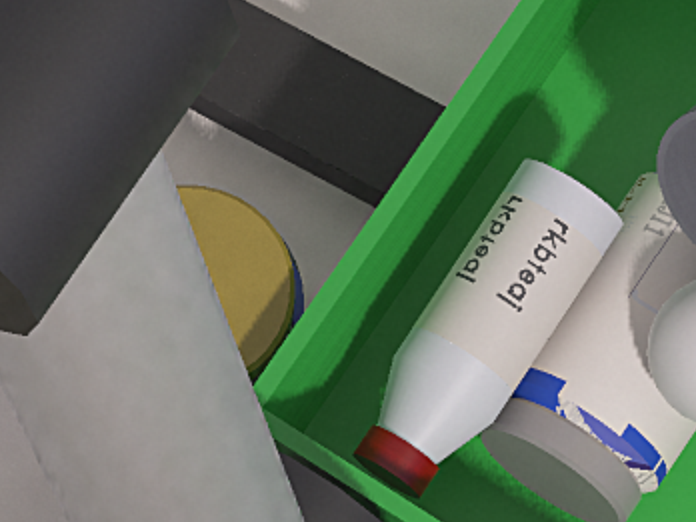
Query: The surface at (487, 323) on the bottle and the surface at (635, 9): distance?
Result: About 0.6 ft
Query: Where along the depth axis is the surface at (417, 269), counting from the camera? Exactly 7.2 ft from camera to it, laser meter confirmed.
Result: 7.2 ft
